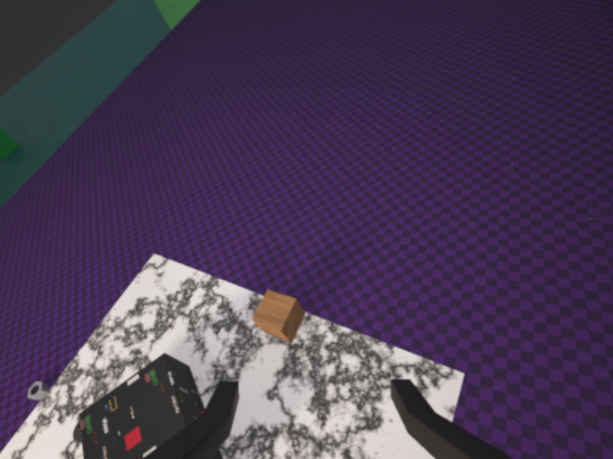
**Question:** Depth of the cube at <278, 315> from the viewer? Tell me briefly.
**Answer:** Around 13.6in.

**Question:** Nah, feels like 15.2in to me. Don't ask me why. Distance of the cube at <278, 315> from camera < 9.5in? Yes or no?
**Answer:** no

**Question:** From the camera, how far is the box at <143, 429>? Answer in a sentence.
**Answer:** I'd say 11.8in.

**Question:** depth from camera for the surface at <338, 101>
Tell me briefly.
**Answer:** Approximately 23.9in.

